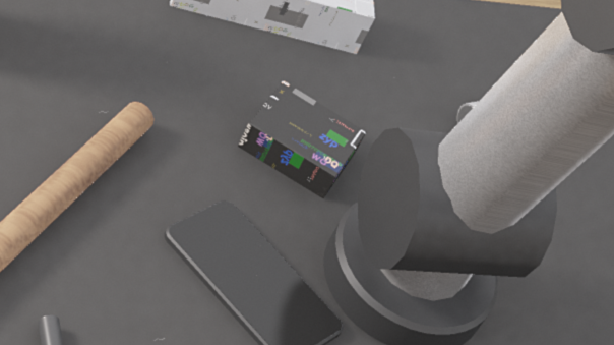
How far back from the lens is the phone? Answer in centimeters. 110.9 centimeters.
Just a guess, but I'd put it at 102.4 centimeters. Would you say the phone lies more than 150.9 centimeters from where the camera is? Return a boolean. False
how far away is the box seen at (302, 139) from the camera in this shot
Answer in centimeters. 119.8 centimeters, roughly.
